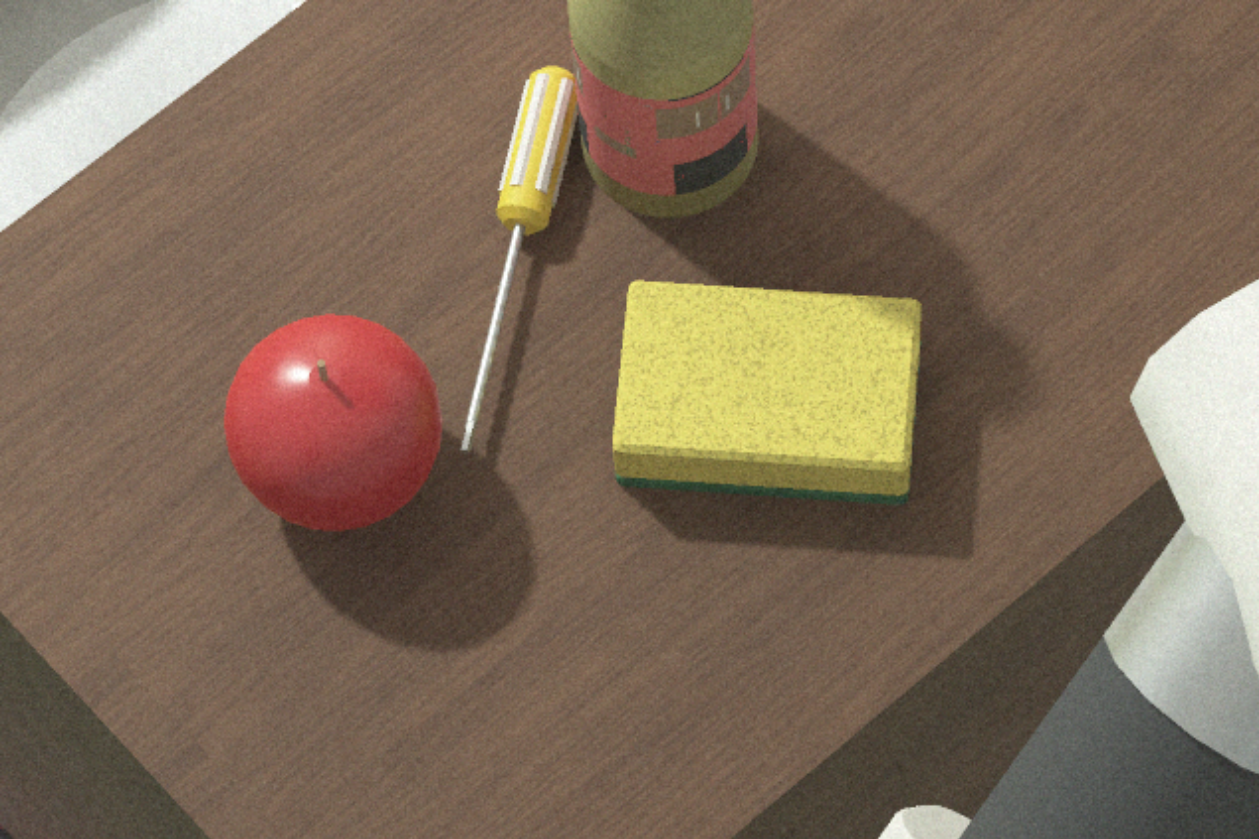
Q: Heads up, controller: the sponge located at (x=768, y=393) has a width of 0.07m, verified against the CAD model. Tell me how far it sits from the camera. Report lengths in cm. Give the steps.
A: Actual span = 7.0 cm (your figure)
Opposite edges: (759, 495), (773, 289)
Span in pixels = sqrt((773 - 759)**2 + (495 - 289)**2) = 206 px
Focal length ~ 5380 px
Depth = focal length * actual span / span in pixels = 5380 * 7.0 / 206 = 182.8 cm
